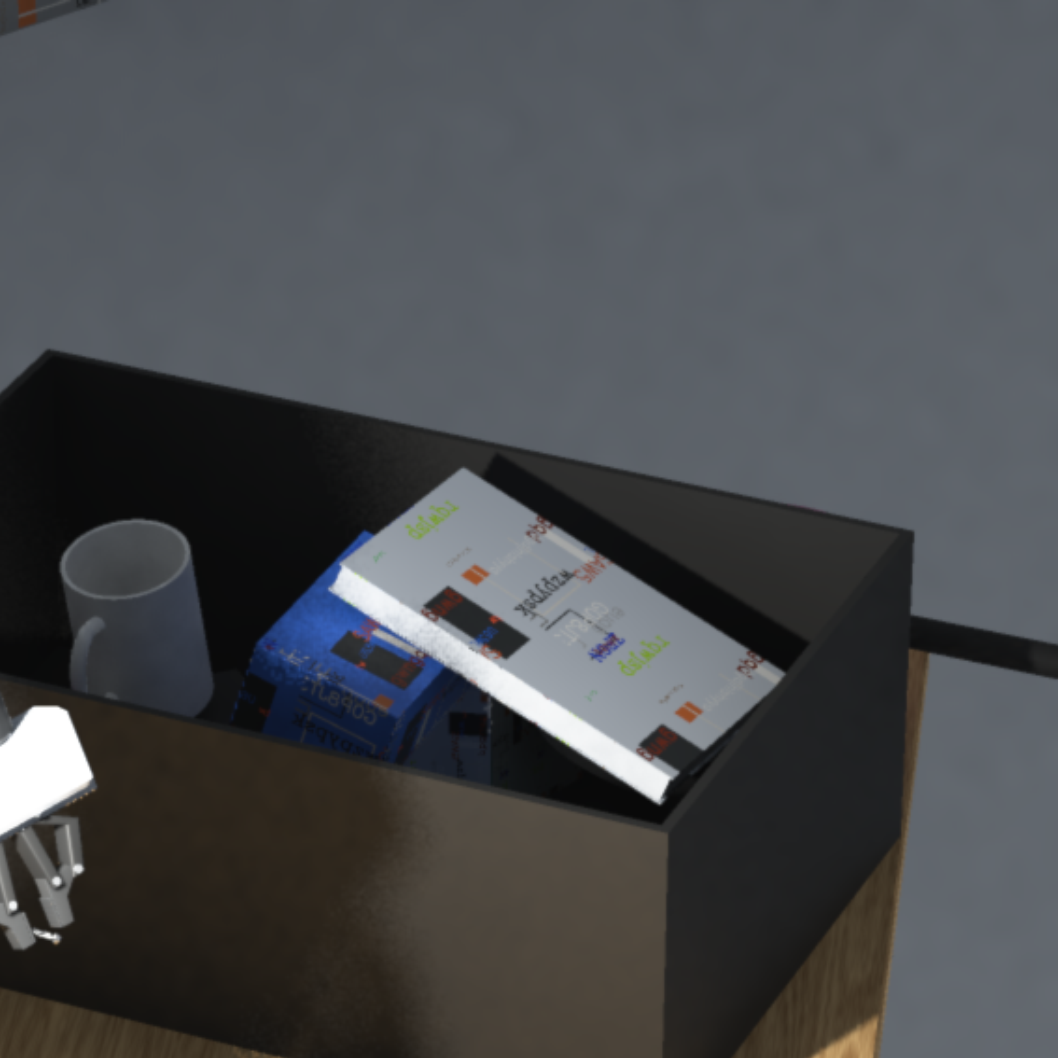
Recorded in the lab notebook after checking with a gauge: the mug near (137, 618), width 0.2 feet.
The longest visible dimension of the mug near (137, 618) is 0.3 feet.
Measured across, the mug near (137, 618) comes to 0.2 feet.
